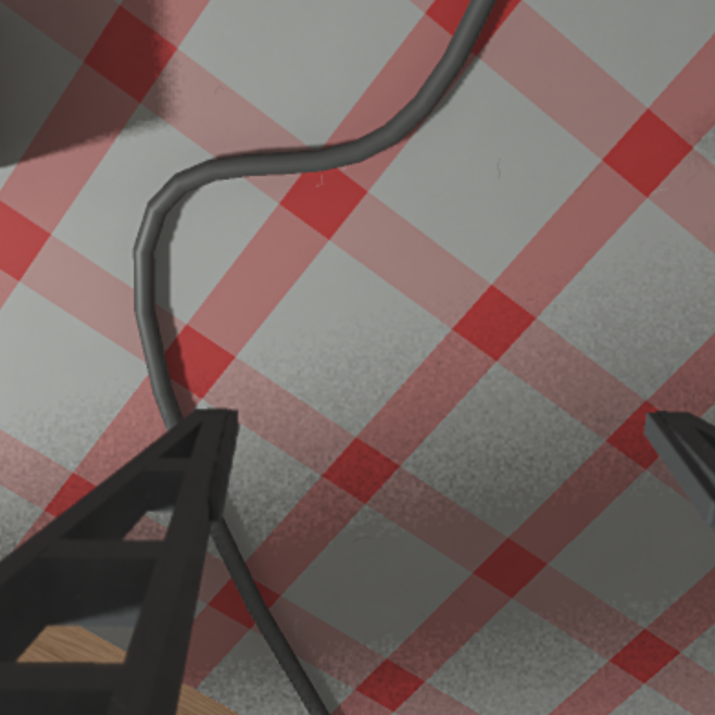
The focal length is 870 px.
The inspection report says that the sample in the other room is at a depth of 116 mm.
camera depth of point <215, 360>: 243 mm
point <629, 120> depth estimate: 221 mm
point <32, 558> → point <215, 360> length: 145 mm
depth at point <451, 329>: 243 mm
